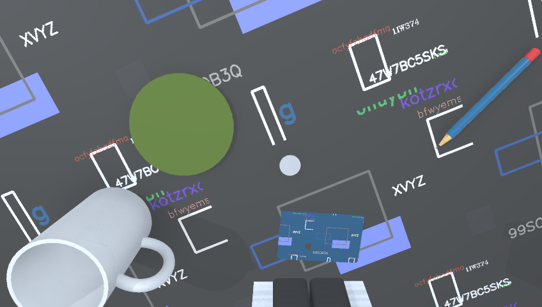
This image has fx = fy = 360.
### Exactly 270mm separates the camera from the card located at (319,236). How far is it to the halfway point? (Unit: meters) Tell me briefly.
That comes to 0.135 m.

